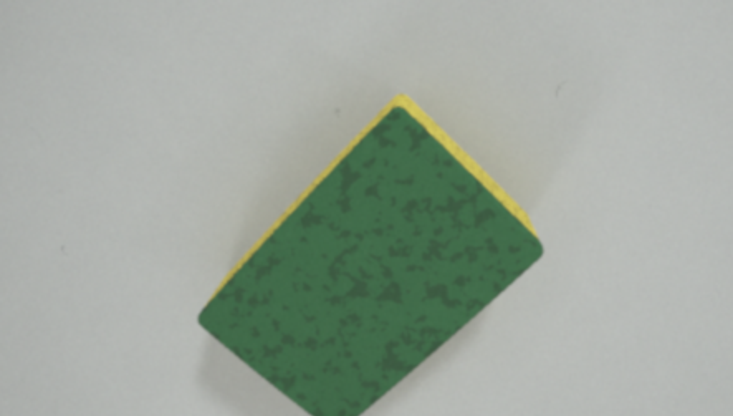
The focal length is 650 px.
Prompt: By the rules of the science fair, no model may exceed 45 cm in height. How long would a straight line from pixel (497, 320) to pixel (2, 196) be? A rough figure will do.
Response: About 19 cm

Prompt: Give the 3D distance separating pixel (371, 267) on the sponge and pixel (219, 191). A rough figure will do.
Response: About 6 cm

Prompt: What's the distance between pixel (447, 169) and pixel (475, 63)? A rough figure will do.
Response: About 4 cm

